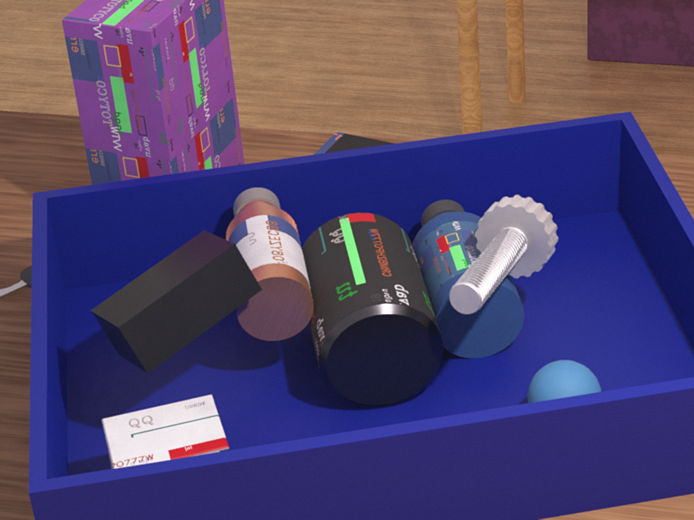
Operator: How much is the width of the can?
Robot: 7.2 centimetres
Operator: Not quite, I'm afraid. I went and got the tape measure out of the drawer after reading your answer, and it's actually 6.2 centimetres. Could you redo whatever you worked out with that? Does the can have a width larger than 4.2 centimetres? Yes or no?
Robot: Yes
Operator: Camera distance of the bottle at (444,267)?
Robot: 93.7 centimetres
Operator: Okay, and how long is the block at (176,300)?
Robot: 7.7 centimetres
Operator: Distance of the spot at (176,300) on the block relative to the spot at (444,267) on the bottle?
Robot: 15.2 centimetres
